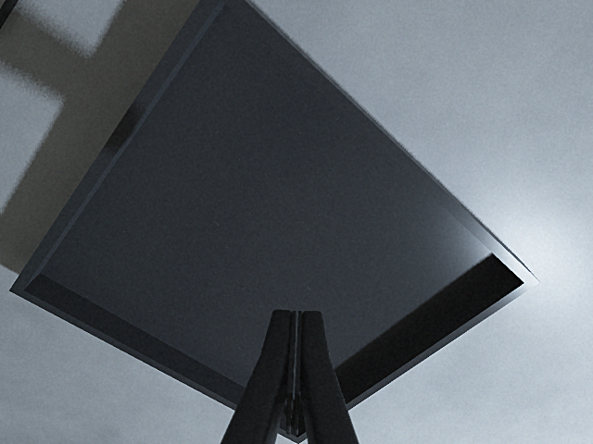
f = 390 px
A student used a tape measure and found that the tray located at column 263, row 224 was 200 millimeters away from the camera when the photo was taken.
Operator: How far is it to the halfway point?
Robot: 100 millimeters
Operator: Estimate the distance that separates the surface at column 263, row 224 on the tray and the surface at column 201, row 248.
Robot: roughly 37 millimeters
